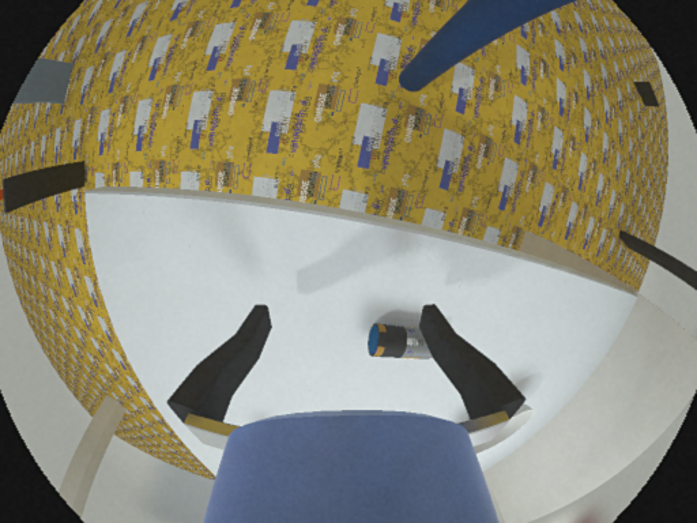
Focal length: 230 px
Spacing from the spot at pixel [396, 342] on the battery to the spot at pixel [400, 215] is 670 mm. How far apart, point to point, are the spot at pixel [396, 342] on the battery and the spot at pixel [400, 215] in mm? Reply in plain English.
I get 670 mm.
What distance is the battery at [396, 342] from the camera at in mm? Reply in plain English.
158 mm.
